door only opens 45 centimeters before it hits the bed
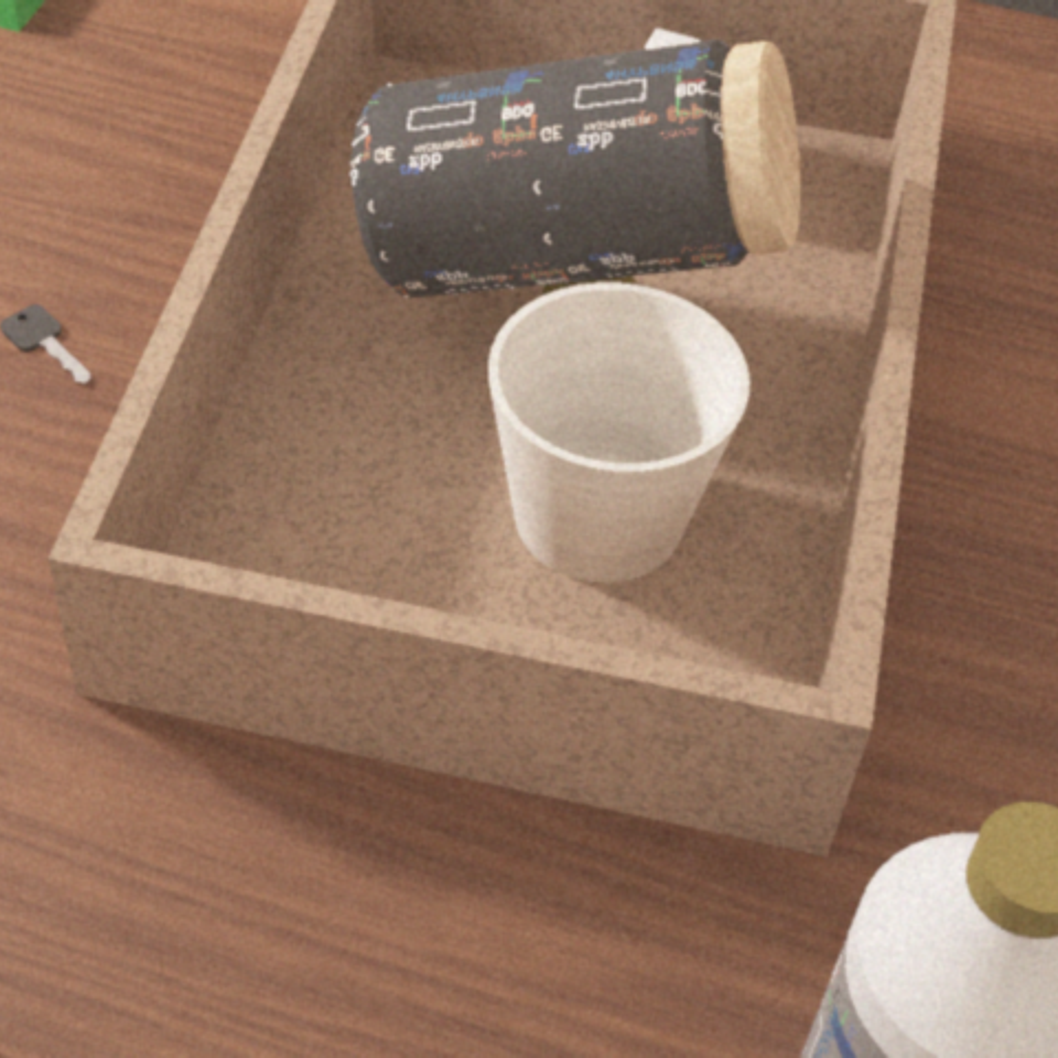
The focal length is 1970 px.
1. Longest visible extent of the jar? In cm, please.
Probably 16.2 centimeters.
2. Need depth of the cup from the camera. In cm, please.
73.5 centimeters.
